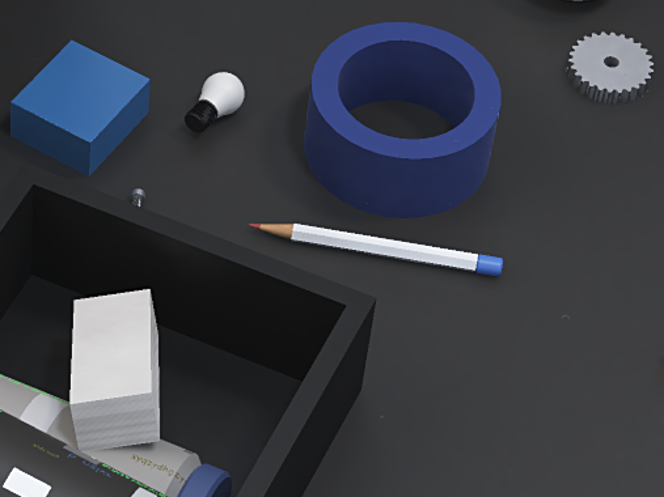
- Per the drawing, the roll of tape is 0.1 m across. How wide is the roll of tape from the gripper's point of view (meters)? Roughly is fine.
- 0.1 m.
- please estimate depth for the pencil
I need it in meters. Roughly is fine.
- 1.5 m.
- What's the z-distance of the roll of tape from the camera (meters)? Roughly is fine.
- 1.6 m.
